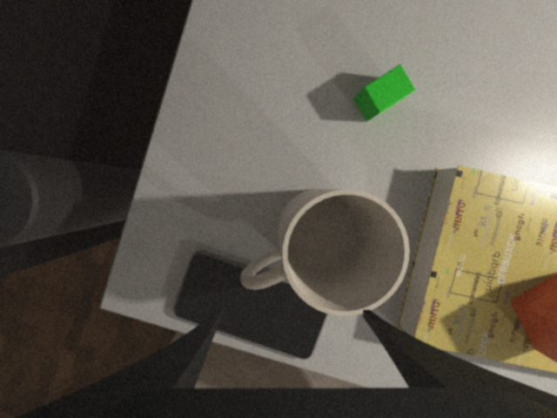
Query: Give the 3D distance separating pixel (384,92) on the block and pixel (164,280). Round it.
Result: 26cm
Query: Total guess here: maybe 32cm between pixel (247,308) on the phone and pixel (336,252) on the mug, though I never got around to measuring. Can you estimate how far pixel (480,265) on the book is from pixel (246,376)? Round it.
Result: 75cm
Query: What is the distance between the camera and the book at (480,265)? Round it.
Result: 27cm
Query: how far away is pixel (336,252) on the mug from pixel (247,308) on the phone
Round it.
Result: 10cm
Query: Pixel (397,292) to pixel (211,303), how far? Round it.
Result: 18cm
